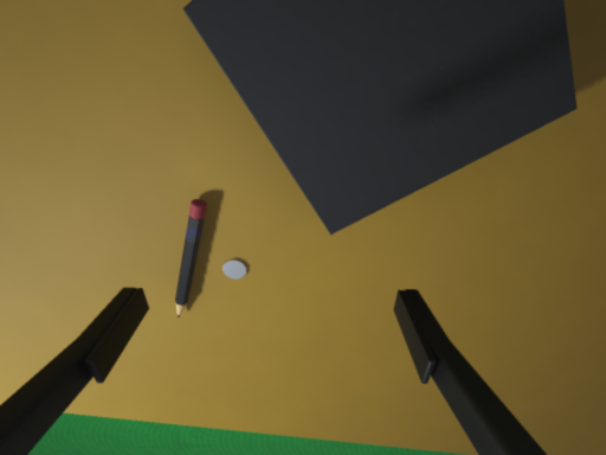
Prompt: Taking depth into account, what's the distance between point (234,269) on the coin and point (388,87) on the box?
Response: 16.9 cm

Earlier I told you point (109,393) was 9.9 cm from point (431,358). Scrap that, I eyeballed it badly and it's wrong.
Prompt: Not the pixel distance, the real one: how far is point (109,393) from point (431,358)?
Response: 37.6 cm

